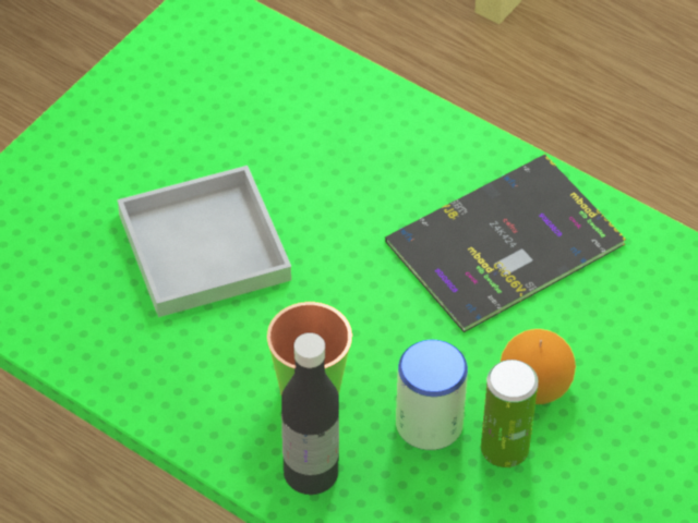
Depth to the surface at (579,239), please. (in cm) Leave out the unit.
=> 257
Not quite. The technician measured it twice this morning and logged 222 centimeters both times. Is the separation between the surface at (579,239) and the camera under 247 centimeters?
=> yes
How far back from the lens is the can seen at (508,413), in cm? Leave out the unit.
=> 199
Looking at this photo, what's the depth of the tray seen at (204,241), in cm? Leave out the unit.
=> 222
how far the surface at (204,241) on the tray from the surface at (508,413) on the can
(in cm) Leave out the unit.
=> 41
